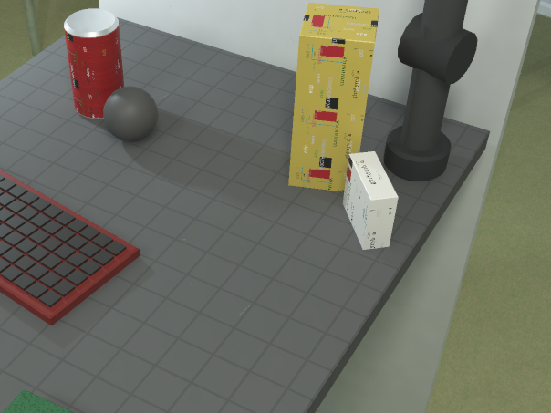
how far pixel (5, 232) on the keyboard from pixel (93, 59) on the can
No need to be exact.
That's roughly 10in.
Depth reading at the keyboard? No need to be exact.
38in, roughly.
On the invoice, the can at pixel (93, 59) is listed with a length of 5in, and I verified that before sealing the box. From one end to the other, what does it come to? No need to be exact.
5in.
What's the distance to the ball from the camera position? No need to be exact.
It's 39in away.
